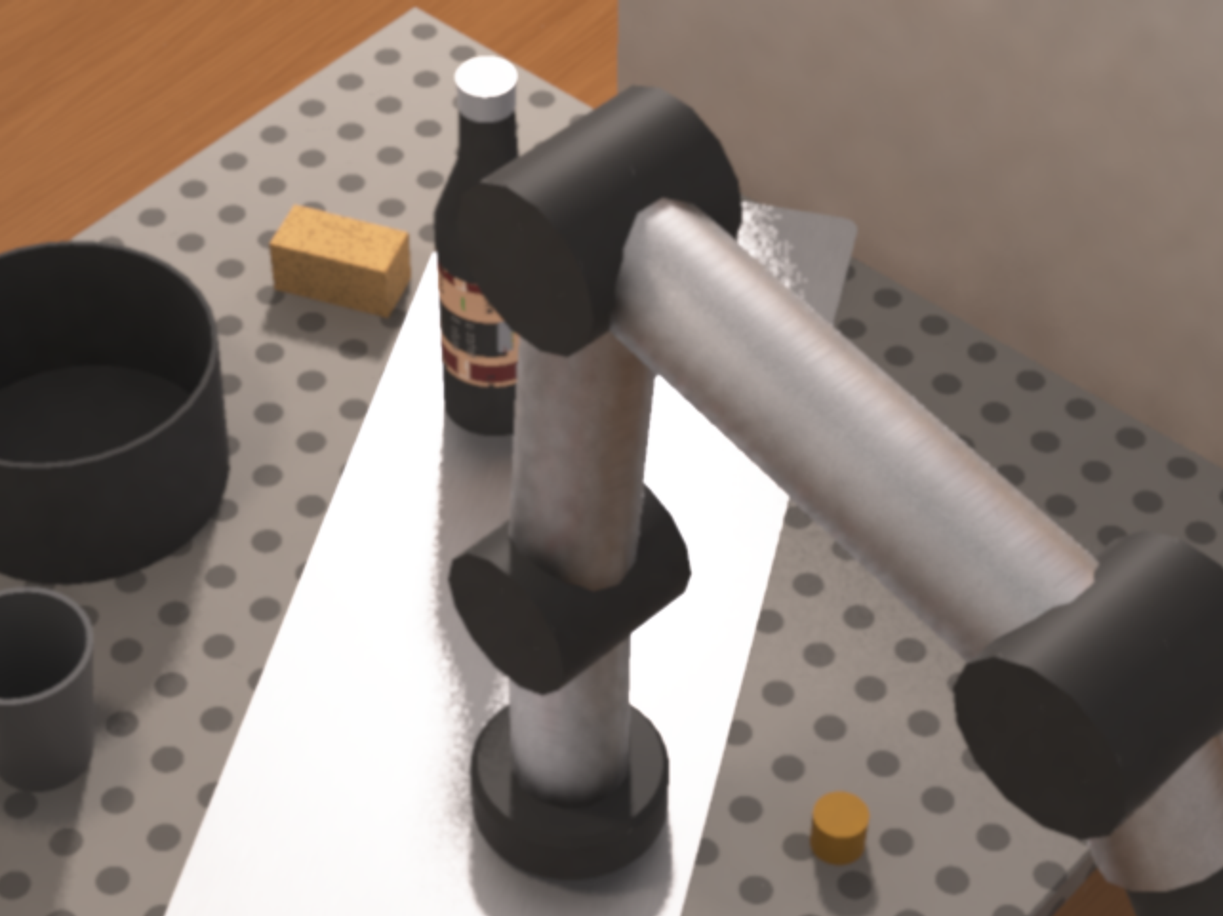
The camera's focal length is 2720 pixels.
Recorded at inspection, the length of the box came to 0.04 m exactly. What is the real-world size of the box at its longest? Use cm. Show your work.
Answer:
Real size = 4.0 cm, as given
No estimate is needed, so the answer is 4.0 cm.
